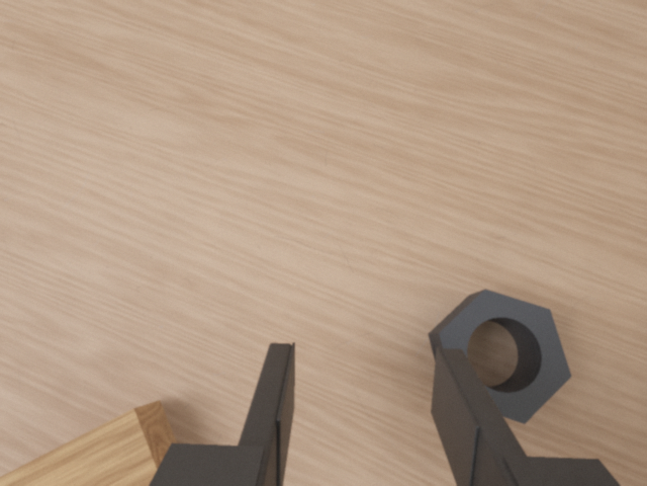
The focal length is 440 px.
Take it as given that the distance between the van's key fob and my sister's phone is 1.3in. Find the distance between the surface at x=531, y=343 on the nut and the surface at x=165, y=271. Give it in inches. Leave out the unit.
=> 5.5
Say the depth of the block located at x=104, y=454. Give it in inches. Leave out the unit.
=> 5.7
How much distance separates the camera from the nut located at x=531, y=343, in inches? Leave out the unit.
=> 6
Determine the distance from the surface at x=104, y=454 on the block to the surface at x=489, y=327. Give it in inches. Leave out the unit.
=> 5.6
